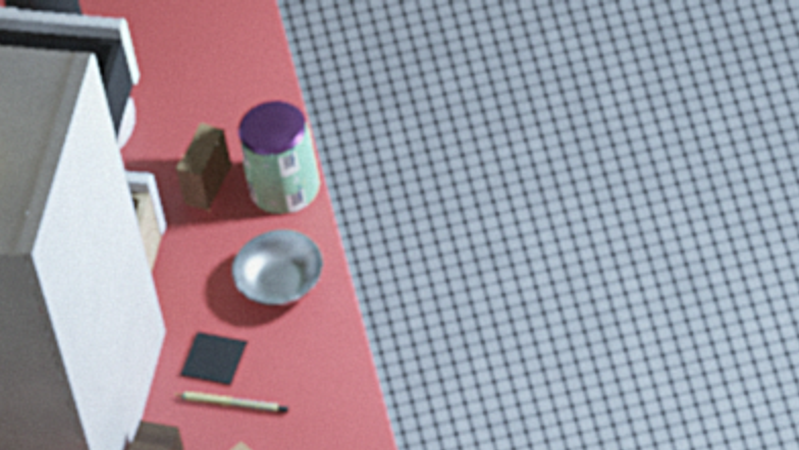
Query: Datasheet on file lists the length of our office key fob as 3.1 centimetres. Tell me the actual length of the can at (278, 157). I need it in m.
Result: 0.12 m.
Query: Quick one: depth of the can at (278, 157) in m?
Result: 4.49 m.
